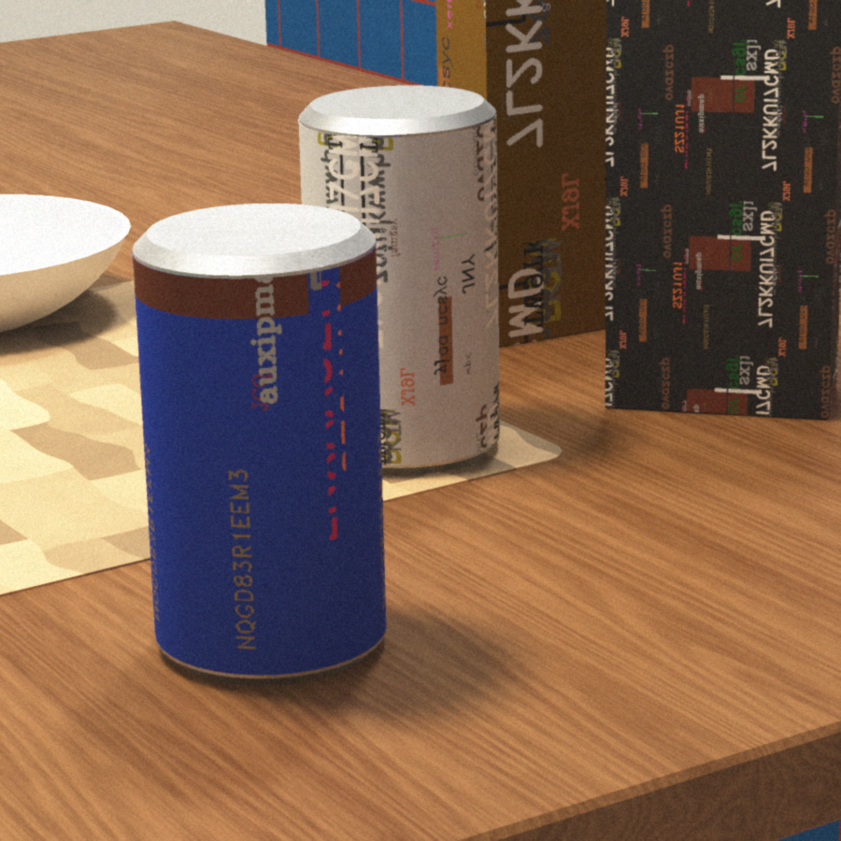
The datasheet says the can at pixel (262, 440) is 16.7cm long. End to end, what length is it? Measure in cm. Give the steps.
Real span ≈ 16.7 cm (from the question)
Answer: 16.7 cm
